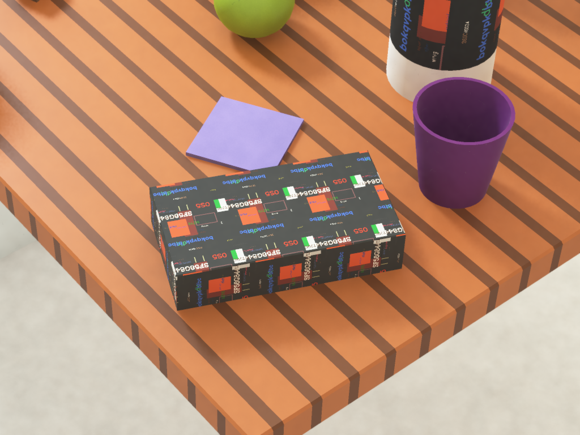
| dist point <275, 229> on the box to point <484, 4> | 0.25 m |
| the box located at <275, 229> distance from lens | 1.042 m |
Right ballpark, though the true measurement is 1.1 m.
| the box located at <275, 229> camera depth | 1.1 m |
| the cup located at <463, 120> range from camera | 1.186 m |
